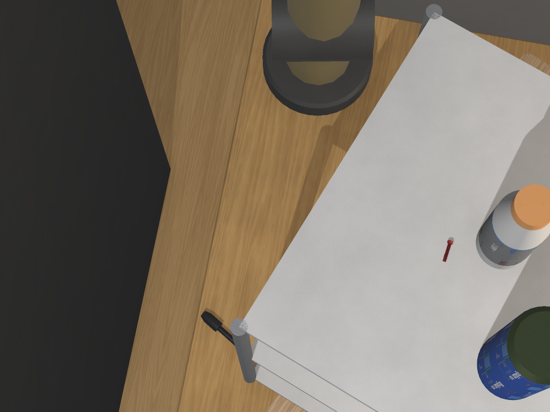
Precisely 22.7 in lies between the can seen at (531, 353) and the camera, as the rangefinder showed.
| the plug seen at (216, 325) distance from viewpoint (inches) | 37.3 |
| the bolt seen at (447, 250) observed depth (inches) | 26.9 |
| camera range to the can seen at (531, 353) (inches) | 22.7 |
